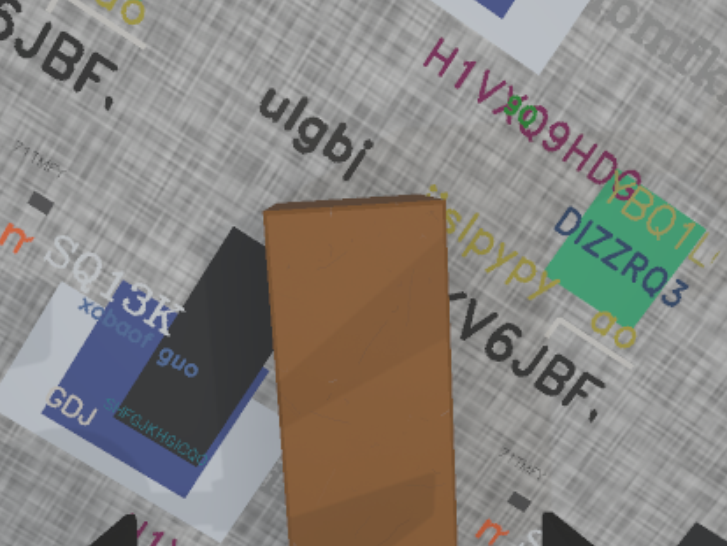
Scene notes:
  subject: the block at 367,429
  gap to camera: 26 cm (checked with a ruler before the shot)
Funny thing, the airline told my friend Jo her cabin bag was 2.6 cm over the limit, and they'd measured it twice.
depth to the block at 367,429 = 26 cm
